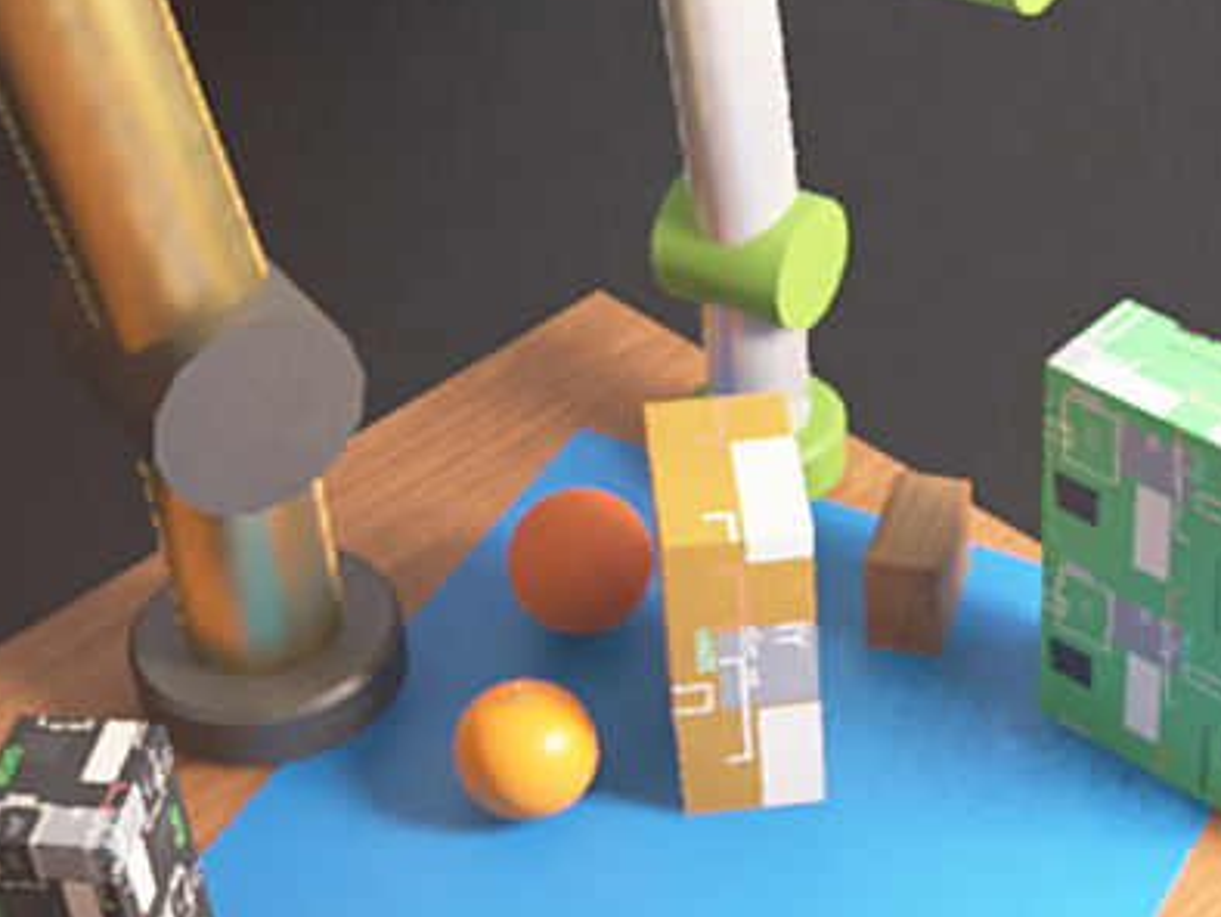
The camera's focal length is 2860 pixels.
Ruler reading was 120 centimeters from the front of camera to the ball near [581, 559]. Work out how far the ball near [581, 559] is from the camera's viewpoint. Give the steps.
Depth = 120.0 cm (your figure)
So the depth is 120.0 cm.
